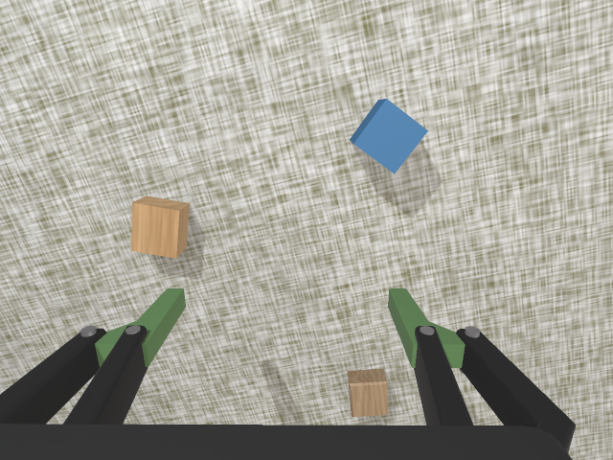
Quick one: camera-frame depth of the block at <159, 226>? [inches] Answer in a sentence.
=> The z-distance from the camera to the block at <159, 226> is 7.7 inches.
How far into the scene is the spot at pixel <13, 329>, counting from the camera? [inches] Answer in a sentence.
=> The distance from the camera to the spot at pixel <13, 329> is 9.3 inches.
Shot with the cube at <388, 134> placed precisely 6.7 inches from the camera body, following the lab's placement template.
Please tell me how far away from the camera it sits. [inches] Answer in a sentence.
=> Along the camera's viewing axis, the cube at <388, 134> is 6.7 inches out.
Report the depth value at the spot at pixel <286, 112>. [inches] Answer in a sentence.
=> The scene depth at the spot at pixel <286, 112> is 7.5 inches.
